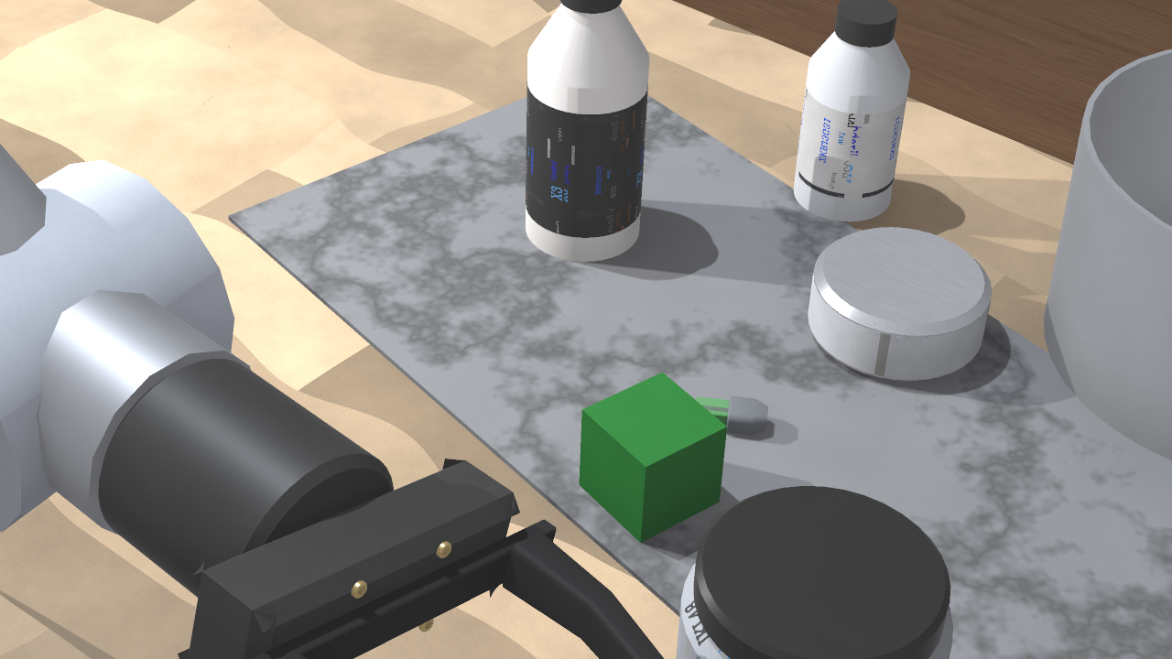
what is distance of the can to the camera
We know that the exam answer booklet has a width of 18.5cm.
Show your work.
Real size ~ 8.3 cm
Edges: (811, 289), (986, 319)
Size in pixels = sqrt((986 - 811)**2 + (319 - 289)**2) = 178 px
Focal length ~ 1880 px
Distance = focal length * real size / size in pixels = 1880 * 8.3 / 178 = 87.7 cm
